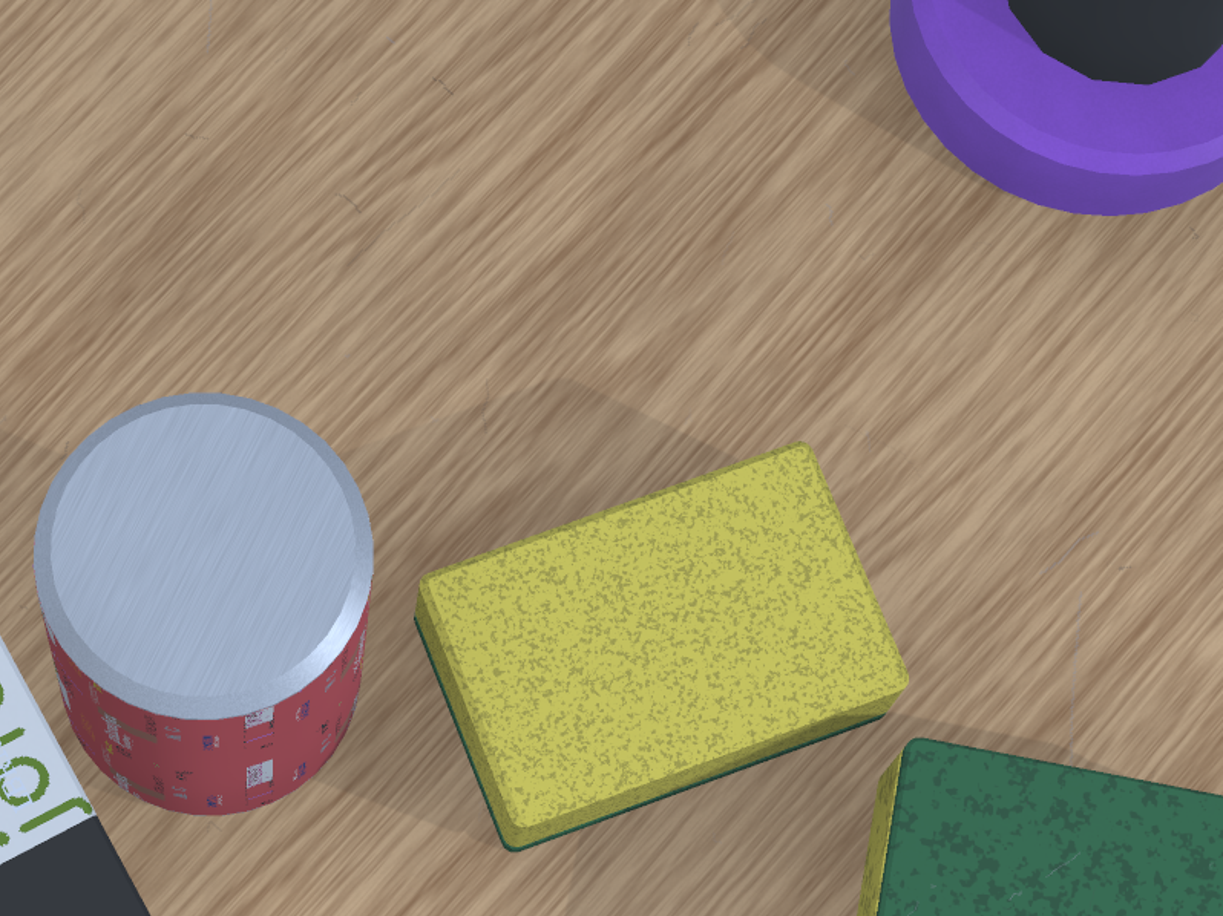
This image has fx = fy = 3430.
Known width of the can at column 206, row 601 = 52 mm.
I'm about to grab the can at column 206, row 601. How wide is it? 52 mm
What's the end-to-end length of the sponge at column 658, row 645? 77 mm
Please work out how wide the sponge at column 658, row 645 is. 51 mm
